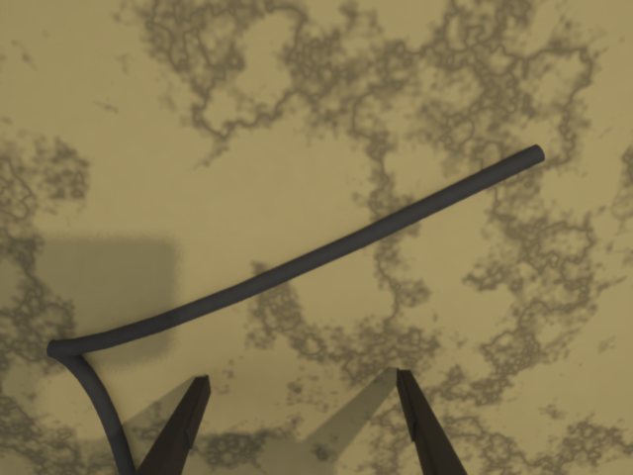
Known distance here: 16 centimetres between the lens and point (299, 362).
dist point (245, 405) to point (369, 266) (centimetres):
8
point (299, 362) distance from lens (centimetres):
16
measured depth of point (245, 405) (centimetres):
17
